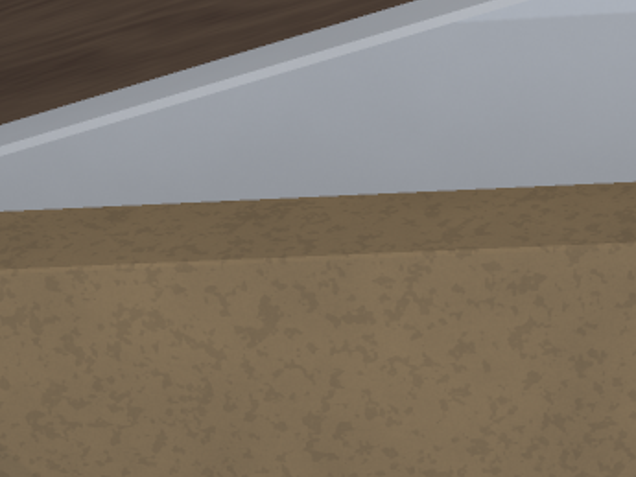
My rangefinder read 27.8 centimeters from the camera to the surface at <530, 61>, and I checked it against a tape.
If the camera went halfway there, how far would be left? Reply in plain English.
That comes to 13.9 centimeters.
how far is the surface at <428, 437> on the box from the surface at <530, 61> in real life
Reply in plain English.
Taking depth into account, the surface at <428, 437> on the box and the surface at <530, 61> are 9.4 centimeters apart.
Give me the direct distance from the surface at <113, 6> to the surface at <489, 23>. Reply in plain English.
The direct distance between the surface at <113, 6> and the surface at <489, 23> works out to 81.6 centimeters.
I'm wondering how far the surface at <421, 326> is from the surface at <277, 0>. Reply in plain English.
In the real scene, the surface at <277, 0> and the surface at <421, 326> are separated by 79 centimeters, point to point.
